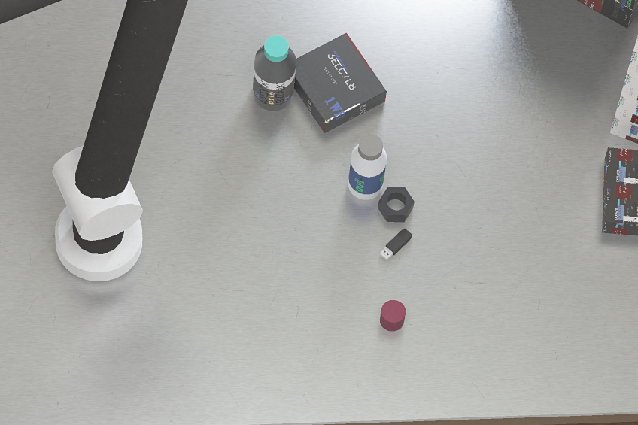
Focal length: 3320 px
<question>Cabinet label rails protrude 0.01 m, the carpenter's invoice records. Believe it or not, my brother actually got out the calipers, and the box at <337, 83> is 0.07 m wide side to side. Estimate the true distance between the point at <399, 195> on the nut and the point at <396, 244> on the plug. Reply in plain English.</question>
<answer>0.05 m</answer>
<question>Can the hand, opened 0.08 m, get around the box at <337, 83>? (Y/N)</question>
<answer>Y</answer>
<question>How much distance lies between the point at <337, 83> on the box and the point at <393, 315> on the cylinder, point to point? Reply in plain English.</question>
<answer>0.24 m</answer>
